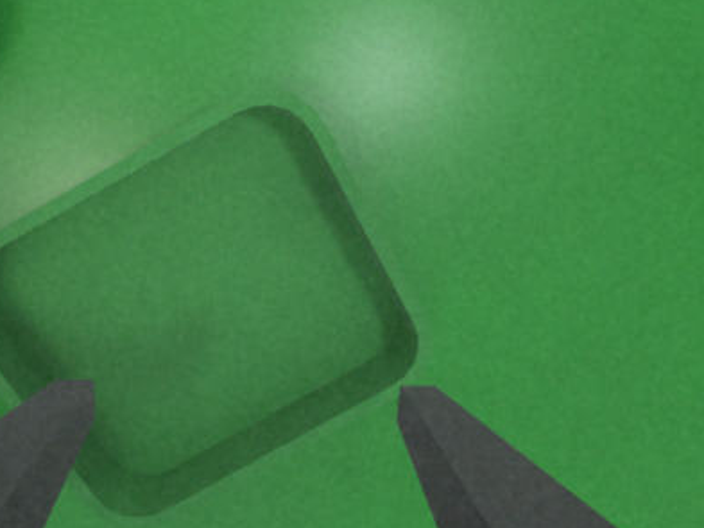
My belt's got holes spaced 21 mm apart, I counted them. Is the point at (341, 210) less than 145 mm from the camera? no
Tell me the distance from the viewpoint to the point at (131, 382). 220 mm
